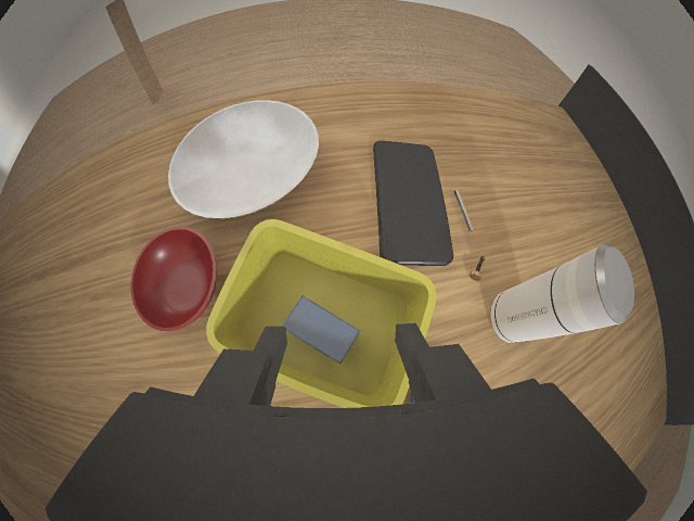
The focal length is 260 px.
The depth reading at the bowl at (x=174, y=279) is 8.4in.
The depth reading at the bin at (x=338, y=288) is 8.8in.
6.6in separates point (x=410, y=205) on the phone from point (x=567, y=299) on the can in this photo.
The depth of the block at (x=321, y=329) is 7.1in.
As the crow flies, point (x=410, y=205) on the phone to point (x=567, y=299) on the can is 6.6in.
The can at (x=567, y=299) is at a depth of 5in.
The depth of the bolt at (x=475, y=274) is 9in.
